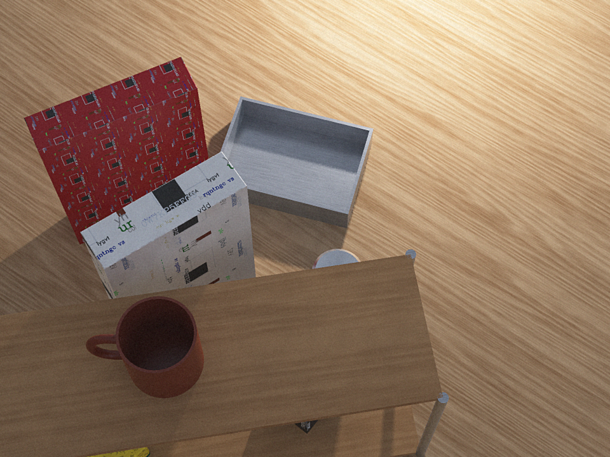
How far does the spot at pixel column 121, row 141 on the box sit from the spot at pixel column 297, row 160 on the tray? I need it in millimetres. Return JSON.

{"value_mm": 317}

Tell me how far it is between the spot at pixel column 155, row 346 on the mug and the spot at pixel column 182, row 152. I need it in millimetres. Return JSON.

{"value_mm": 332}

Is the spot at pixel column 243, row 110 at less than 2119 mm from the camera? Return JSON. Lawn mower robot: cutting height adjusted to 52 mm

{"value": true}

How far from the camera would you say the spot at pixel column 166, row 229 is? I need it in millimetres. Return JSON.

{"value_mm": 1188}

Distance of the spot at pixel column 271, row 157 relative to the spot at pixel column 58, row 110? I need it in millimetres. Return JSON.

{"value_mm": 370}

